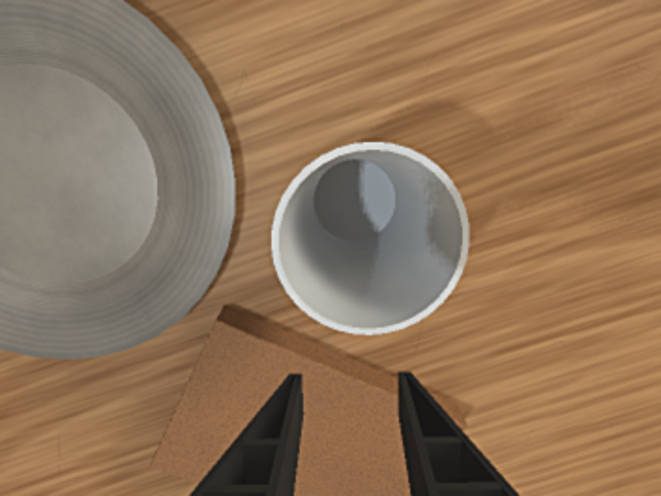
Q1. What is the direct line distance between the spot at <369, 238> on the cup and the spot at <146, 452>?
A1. 0.233 m

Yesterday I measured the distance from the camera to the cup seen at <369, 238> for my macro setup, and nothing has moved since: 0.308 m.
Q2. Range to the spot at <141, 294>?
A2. 0.311 m

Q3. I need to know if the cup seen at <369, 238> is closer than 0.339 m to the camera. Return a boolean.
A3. true

